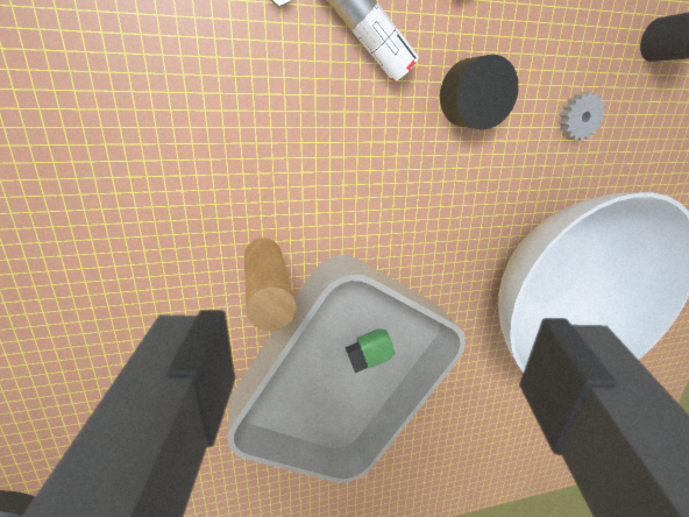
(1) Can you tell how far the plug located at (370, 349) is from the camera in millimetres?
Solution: 314 millimeters
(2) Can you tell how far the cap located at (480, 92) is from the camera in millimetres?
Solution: 252 millimeters
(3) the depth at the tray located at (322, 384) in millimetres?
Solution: 338 millimeters
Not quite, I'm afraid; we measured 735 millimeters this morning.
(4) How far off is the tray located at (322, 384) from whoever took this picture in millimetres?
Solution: 735 millimeters
